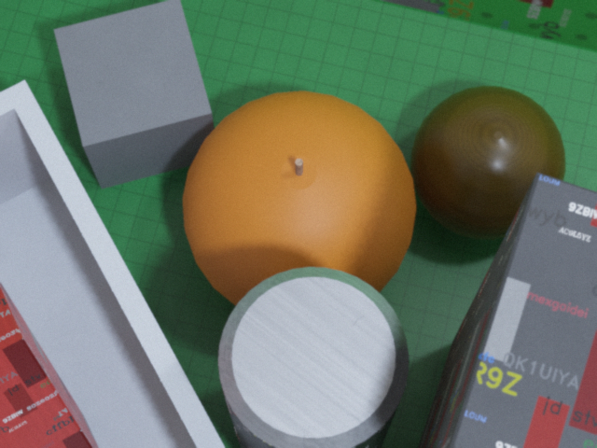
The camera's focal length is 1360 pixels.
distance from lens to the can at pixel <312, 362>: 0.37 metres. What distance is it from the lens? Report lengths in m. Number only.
0.37

